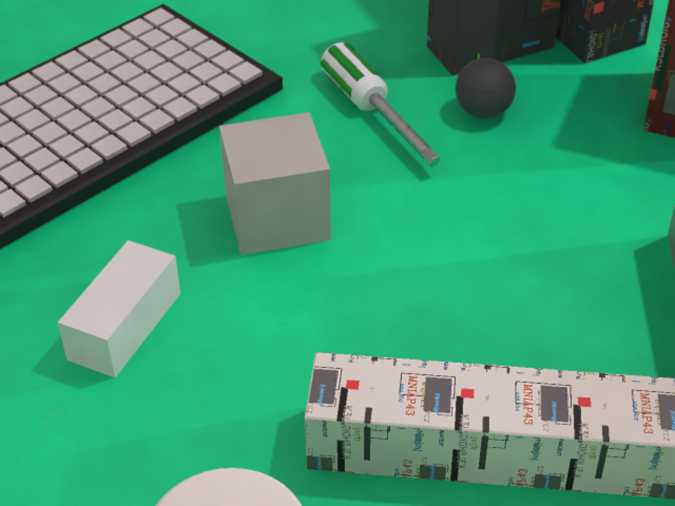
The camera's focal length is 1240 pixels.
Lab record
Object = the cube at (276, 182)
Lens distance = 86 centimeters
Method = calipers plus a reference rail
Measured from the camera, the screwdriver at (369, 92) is 100.1 centimeters away.
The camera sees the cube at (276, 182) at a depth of 86 centimeters.
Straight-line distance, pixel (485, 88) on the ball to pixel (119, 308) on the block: 35 centimeters.
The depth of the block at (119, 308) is 81 centimeters.
